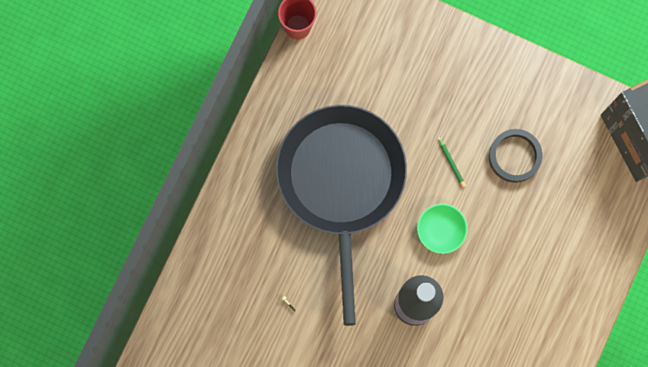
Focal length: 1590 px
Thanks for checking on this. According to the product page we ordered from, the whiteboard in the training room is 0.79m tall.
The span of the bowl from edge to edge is 0.09m.
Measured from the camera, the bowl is 2.93m away.
